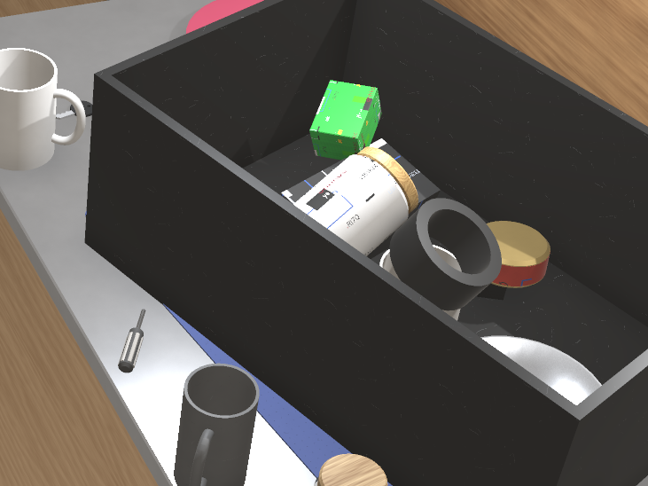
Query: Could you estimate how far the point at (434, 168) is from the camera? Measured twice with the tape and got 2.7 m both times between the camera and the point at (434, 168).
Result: The point at (434, 168) sits 2.7 m from the camera.
